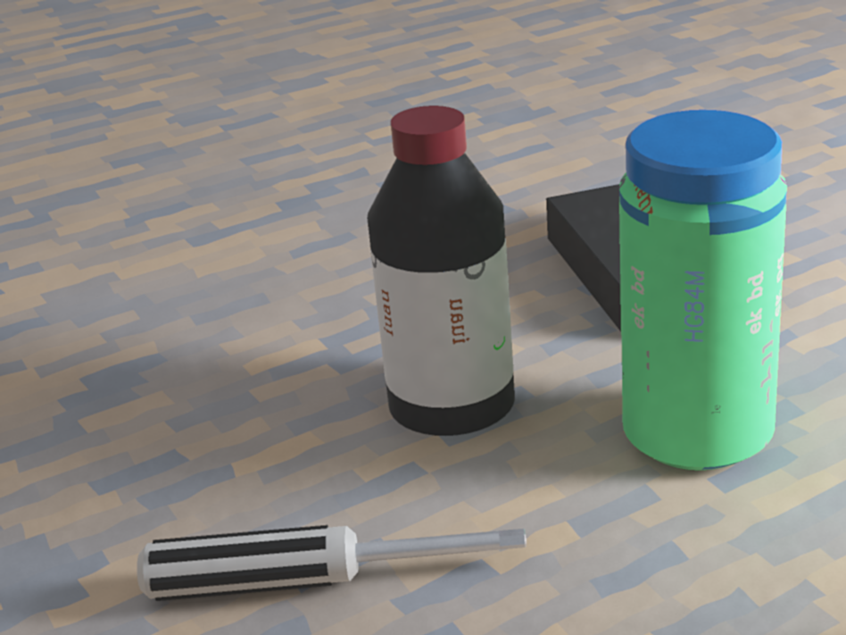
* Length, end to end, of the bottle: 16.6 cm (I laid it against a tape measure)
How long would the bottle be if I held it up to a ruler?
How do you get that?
Physical span ≈ 16.6 cm (your figure)
No estimate is needed, so the answer is 16.6 cm.
